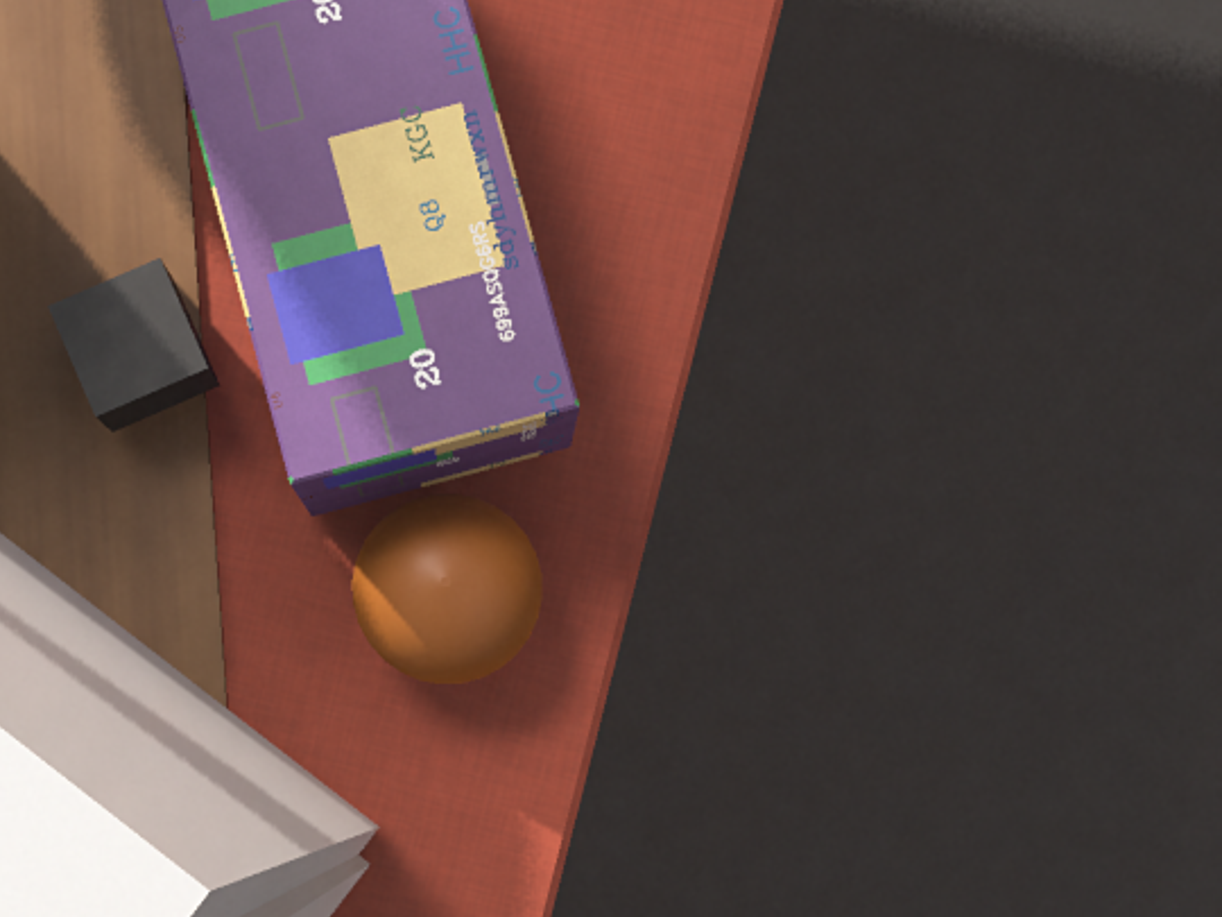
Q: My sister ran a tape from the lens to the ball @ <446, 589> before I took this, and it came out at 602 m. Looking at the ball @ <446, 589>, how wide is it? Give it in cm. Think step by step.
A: 602 m can't be right, so I'll go by the picture.
Distance ≈ 60.2 cm
Endpoints: (354, 588), (541, 588)
Size in the image = 541 − 354 = 187 px
Focal length ≈ 2720 px
Physical size = distance × size in the image / focal length = 60.2 × 187 / 2720 = 4.1 cm
